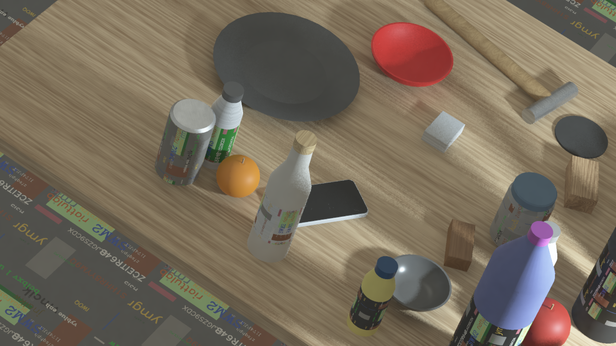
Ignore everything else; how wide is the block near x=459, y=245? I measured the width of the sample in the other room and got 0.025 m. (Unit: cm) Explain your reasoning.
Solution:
Depth: about 308.0 cm
Opposite edges: (446, 243), (472, 246)
Span in pixels = sqrt((472 - 446)^2 + (246 - 243)^2) = 26 px
Focal length: about 2130 px
Physical span = depth * span in pixels / focal length = 308.0 * 26 / 2130 = 3.8 cm
